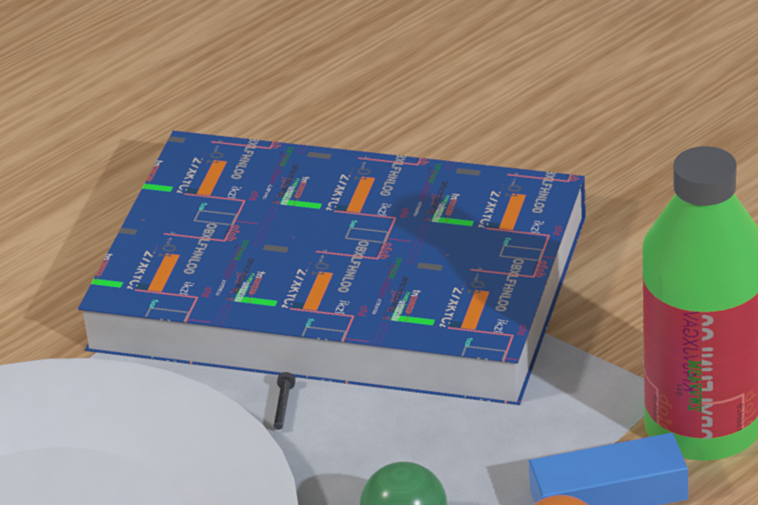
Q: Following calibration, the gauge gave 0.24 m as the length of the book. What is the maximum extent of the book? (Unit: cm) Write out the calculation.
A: Real span ≈ 24.0 cm (from the question)
Answer: 24.0 cm
